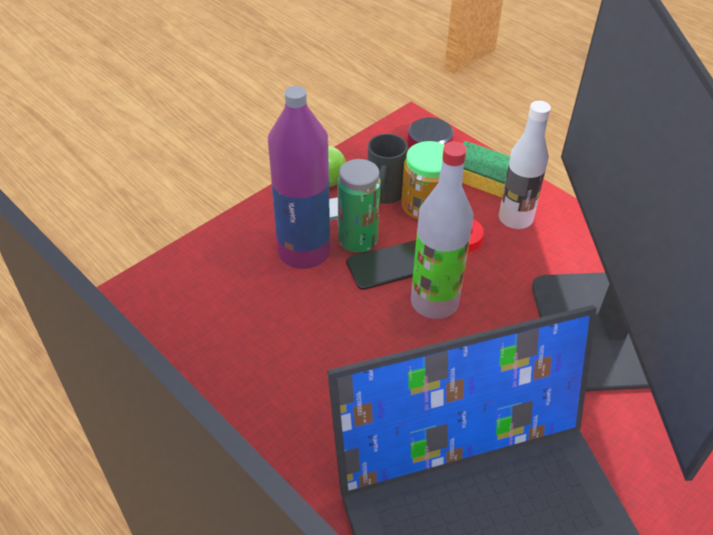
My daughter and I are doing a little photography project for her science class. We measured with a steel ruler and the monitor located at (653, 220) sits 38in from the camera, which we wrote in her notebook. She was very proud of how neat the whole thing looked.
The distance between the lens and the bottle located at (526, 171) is 49in.
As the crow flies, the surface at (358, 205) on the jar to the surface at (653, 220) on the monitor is 17in.
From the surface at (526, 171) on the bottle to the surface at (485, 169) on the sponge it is 6in.
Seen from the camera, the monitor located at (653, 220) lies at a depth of 38in.
